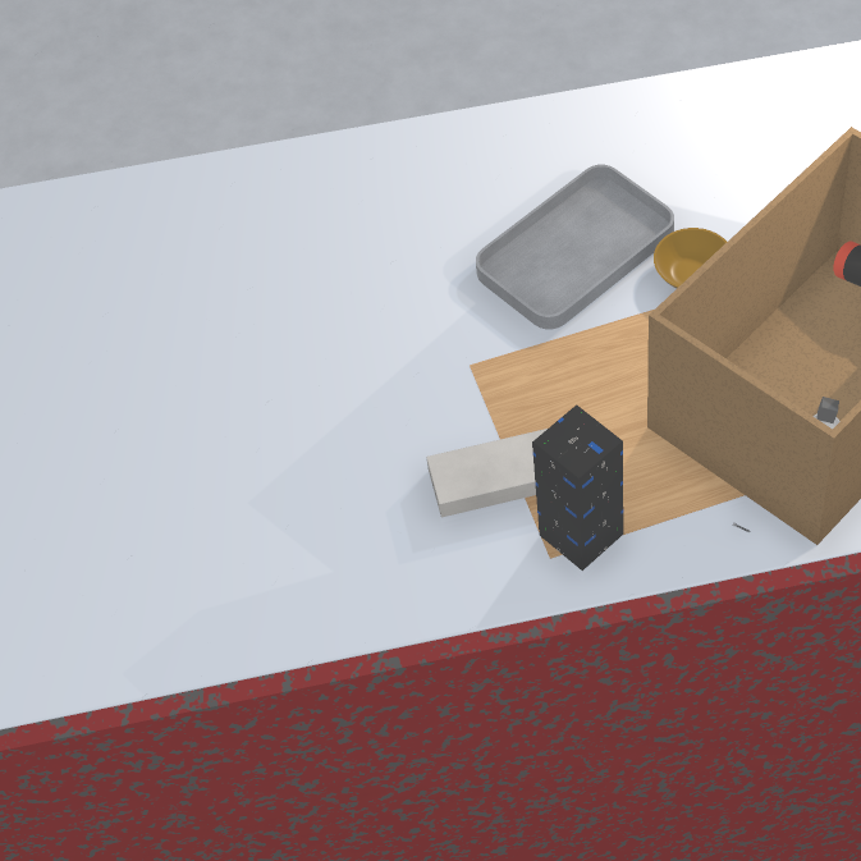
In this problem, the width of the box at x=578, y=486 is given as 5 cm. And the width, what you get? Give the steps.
Real size ≈ 5.0 cm (given)
So the width is 5.0 cm.
